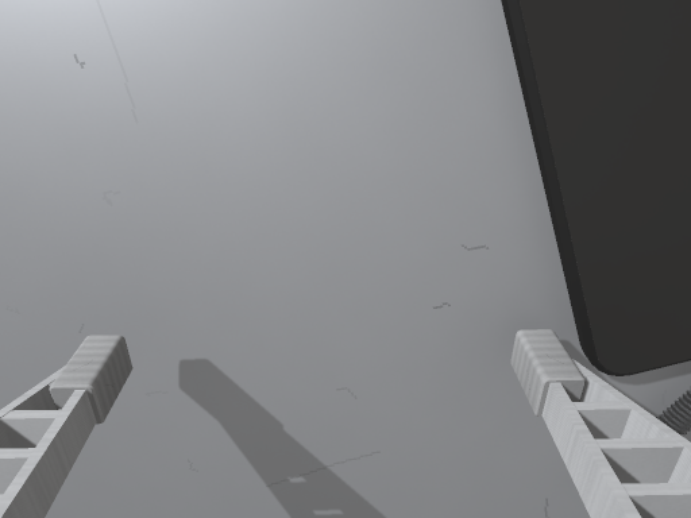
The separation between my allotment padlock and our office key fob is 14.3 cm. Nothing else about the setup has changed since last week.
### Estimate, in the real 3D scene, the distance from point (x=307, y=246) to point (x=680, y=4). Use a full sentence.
Point (x=307, y=246) and point (x=680, y=4) are 9.9 cm apart.

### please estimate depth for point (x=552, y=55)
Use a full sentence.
The camera sees point (x=552, y=55) at a depth of 10.7 cm.

